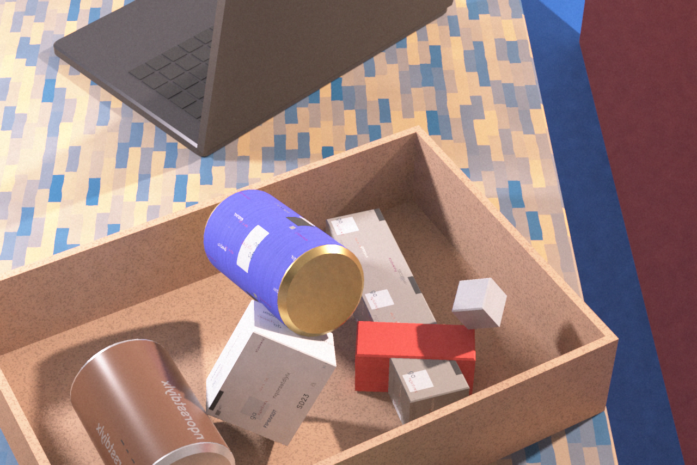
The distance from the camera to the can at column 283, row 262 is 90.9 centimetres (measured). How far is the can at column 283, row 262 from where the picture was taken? 90.9 centimetres
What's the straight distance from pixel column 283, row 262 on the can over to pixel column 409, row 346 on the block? ~11.4 centimetres
